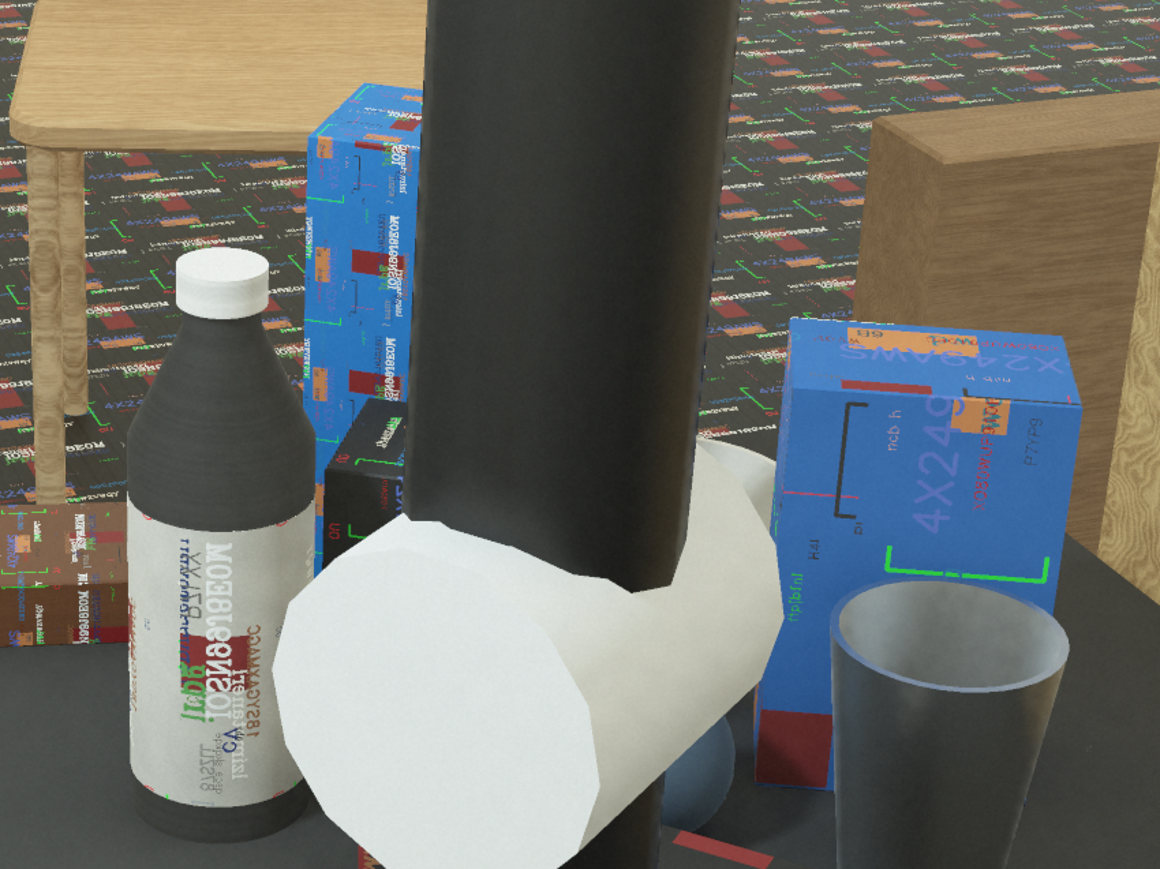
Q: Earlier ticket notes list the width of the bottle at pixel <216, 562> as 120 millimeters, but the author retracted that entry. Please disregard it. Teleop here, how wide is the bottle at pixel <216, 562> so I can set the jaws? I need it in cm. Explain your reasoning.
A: Distance ~ 93.4 cm
Endpoints: (128, 545), (313, 545)
Size in pixels = 313 - 128 = 185 px
Focal length ~ 2810 px
Actual size = distance * size in pixels / focal length = 93.4 * 185 / 2810 = 6.1 cm
